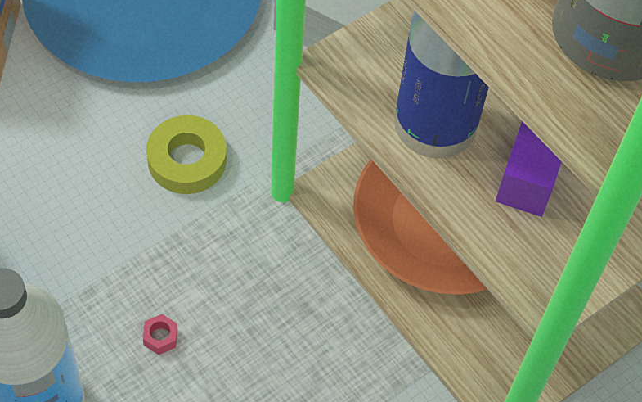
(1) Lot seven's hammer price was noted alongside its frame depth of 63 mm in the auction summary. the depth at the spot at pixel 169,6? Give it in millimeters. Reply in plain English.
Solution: The spot at pixel 169,6 has a depth from the camera of 1198 mm.
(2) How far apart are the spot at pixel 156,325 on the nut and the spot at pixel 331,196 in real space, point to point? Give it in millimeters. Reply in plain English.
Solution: The 3D distance between the spot at pixel 156,325 on the nut and the spot at pixel 331,196 comes to 184 mm.
